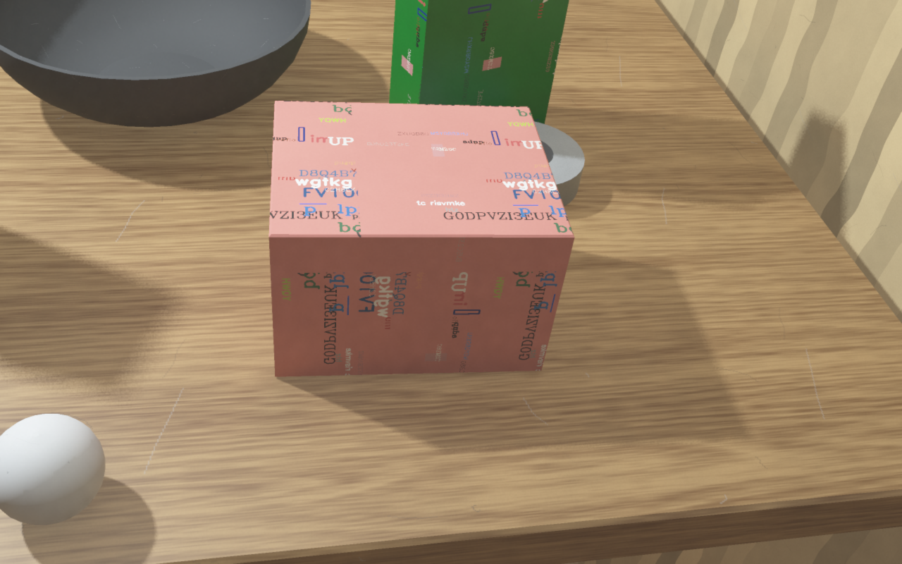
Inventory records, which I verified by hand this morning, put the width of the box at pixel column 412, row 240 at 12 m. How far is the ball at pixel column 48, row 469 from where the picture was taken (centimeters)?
Roughly 30.8 cm
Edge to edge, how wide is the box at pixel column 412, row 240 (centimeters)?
About 12.1 cm, going by the photo. Is 12 m a typo?
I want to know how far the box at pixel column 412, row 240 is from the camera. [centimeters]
Roughly 35.1 cm
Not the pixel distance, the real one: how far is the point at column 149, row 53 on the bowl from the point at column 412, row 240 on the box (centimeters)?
Roughly 32.6 cm
